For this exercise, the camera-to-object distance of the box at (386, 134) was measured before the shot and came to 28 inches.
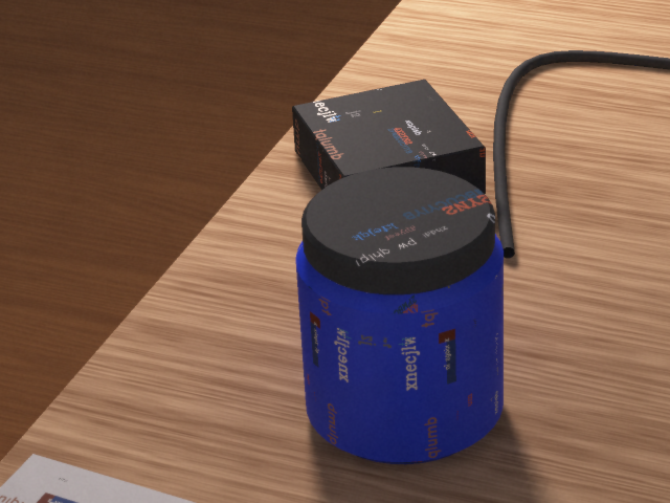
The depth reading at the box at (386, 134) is 28 inches.
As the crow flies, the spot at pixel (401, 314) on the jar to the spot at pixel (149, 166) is 58 inches.
